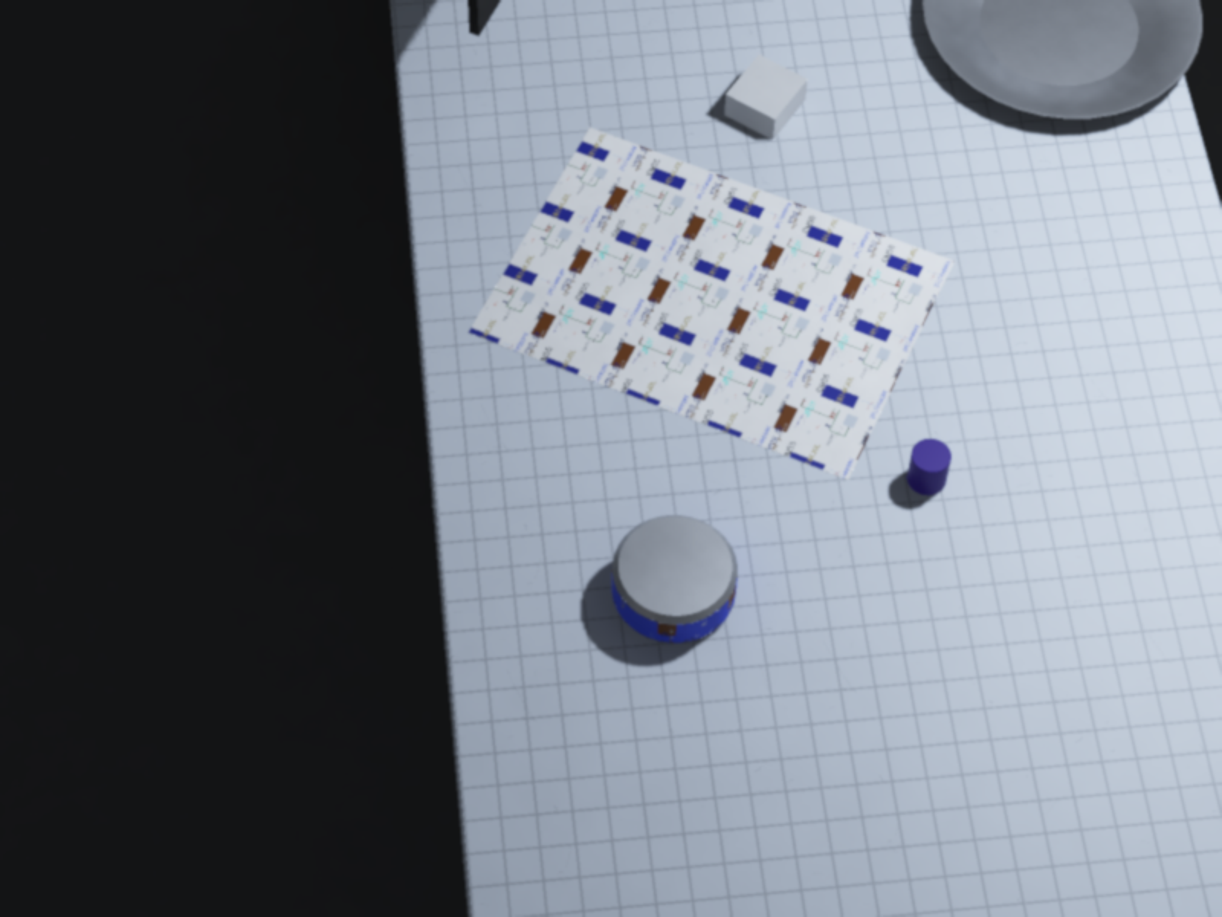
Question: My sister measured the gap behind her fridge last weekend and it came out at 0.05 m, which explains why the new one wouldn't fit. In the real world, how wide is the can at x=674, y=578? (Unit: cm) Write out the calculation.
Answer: Distance from the camera ≈ 187.7 cm
Edges: (613, 579), (737, 579)
Size in the image = 737 - 613 = 124 px
Focal length ≈ 2790 px
Physical size = distance from the camera * size in the image / focal length = 187.7 * 124 / 2790 = 8.3 cm
